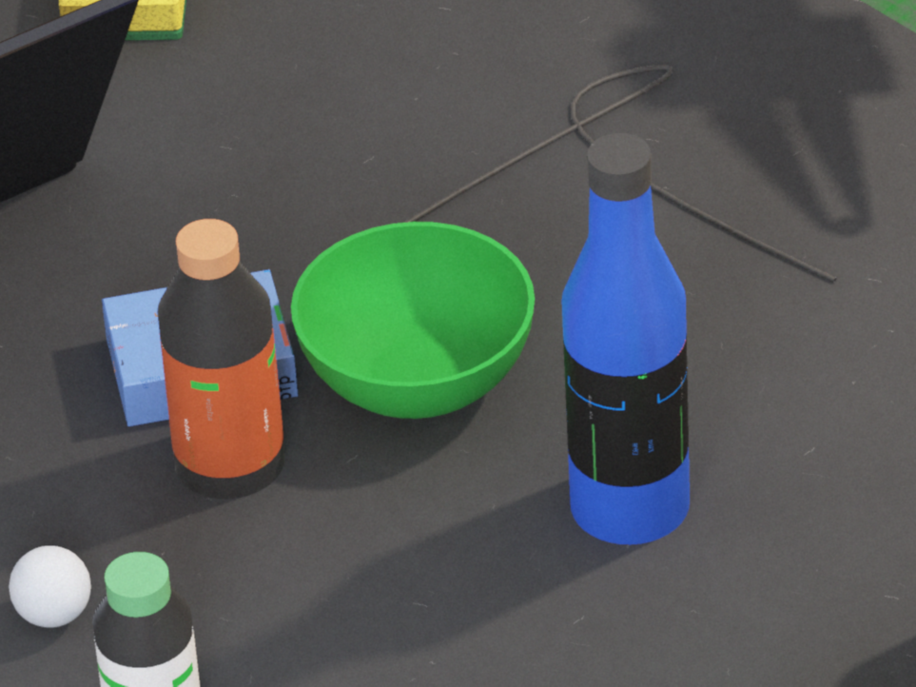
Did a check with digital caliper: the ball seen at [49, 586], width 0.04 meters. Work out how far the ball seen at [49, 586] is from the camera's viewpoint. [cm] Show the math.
Actual size ≈ 4.0 cm (given)
Opposite edges: (21, 615), (78, 557)
Size in pixels = √((78 − 21)² + (615 − 557)²) = 81 px
Focal length ≈ 5170 px
Distance from the camera = focal length × actual size ÷ size in pixels = 5170 × 4.0 ÷ 81 = 255.3 cm
